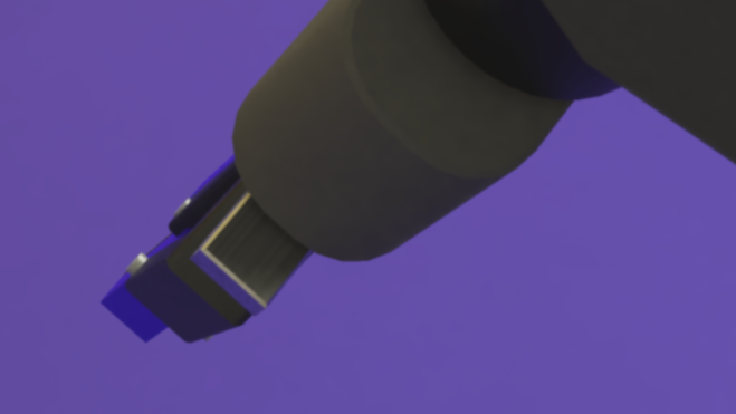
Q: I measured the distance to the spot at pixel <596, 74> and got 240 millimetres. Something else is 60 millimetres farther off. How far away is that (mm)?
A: Going by the figure you gave, it's 300 millimetres.
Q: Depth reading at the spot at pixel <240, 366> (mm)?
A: The camera is 590 millimetres from the spot at pixel <240, 366>.
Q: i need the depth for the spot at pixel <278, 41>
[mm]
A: That's 689 millimetres.
